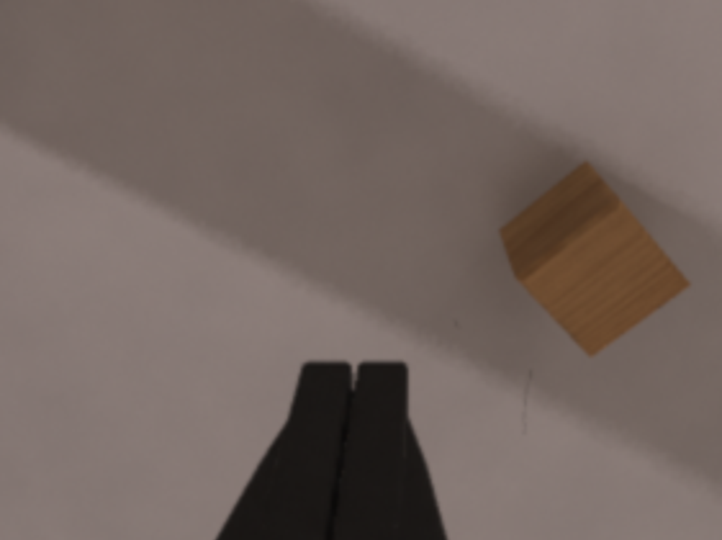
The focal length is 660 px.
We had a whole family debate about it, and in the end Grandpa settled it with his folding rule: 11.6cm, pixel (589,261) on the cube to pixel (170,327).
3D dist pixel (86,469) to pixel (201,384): 4.8cm.
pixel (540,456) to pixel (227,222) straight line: 11.9cm.
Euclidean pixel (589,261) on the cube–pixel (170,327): 11.6cm.
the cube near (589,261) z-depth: 14.7cm.
